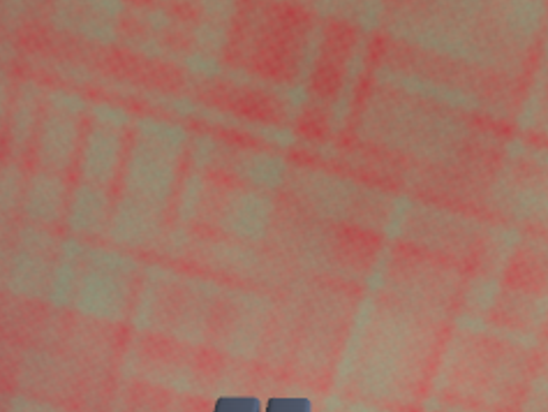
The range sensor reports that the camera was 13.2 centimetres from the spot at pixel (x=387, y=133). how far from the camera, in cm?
The camera is 13.2 cm from the spot at pixel (x=387, y=133).
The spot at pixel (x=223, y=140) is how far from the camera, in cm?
13.4 cm from the camera.
